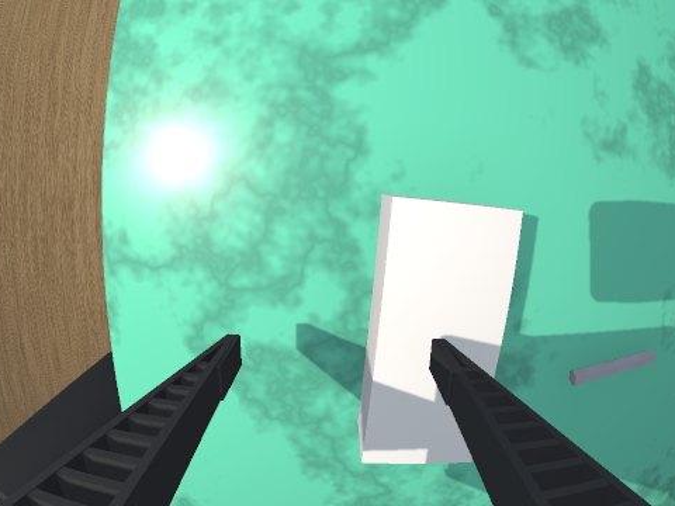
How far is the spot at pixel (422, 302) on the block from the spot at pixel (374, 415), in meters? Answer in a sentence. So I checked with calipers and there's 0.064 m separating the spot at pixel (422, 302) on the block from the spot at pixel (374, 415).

It's 0.064 m.

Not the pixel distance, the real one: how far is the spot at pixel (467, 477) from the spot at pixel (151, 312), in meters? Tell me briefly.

0.244 m

